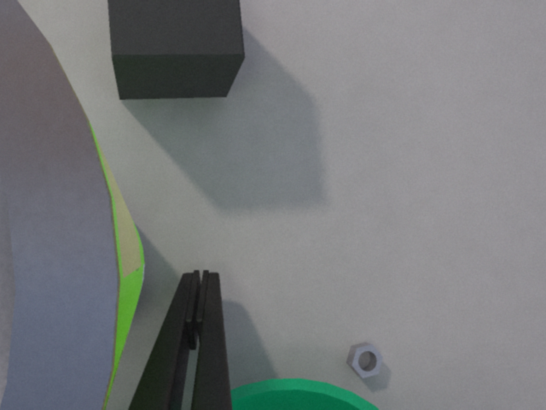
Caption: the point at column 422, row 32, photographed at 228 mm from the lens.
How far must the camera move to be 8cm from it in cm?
14.8cm

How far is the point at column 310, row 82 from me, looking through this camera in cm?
21.2cm

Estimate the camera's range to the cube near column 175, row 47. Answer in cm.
15.6cm

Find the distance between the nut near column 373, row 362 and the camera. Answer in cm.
20.1cm

